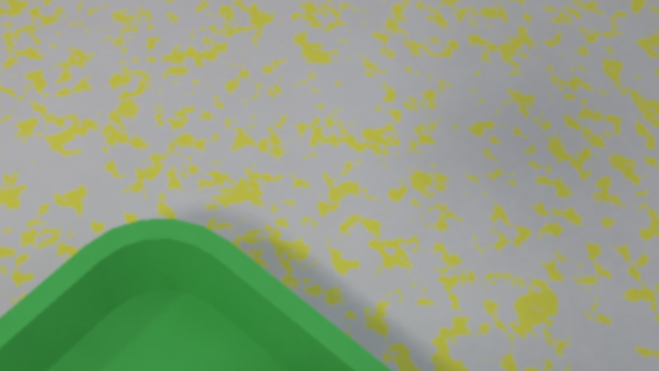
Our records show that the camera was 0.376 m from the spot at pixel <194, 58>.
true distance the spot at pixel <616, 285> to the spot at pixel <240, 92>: 0.21 m
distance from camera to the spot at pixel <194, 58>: 0.376 m
